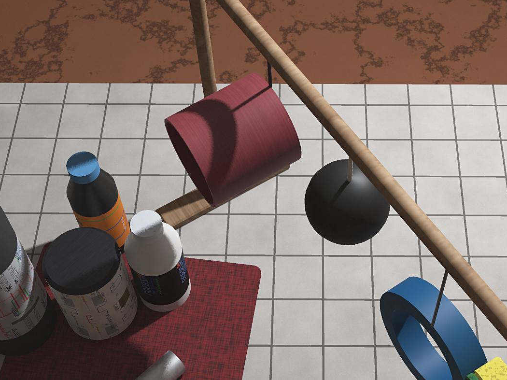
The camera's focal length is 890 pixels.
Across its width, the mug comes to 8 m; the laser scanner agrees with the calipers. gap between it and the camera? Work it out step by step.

8 m can't be right, so I'll go by the picture.
Physical size ≈ 8.0 cm
Opposite edges: (211, 94), (258, 182)
Apparent size = √((258 - 211)² + (182 - 94)²) = 100 px
Depth = focal length · physical size / apparent size = 890 · 8.0 / 100 = 71.2 cm
